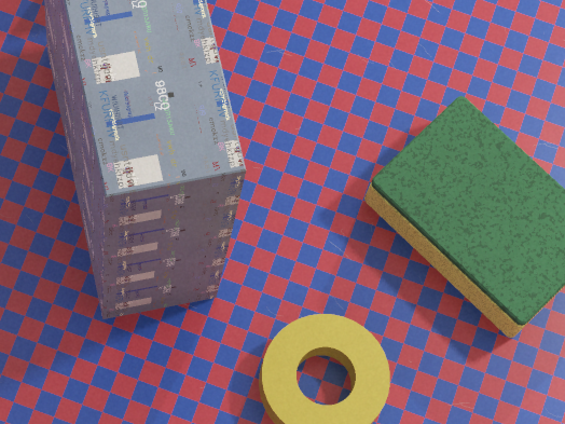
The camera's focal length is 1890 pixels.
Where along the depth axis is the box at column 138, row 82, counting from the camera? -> Roughly 846 mm.
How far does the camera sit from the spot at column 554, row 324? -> Its depth is about 1055 mm.
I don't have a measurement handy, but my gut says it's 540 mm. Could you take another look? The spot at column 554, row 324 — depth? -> I'd estimate 1055 mm.
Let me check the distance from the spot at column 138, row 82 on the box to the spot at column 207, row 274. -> approx 172 mm
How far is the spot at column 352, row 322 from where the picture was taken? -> The depth is 1024 mm.
